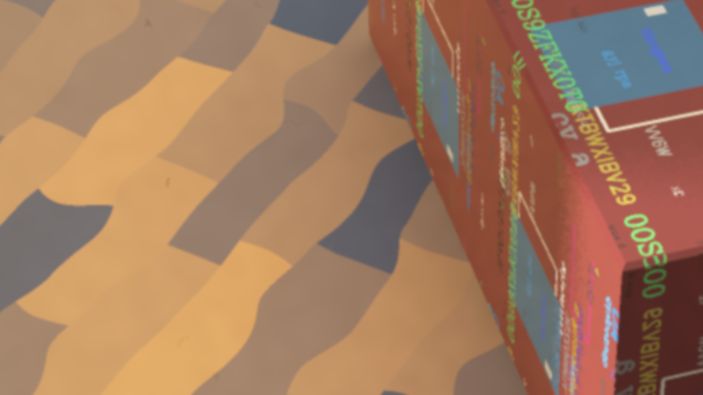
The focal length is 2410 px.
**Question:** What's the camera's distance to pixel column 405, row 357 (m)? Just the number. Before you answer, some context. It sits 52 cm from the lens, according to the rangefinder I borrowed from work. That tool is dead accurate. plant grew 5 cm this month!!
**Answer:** 0.52

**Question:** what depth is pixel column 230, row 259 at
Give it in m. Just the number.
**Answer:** 0.544

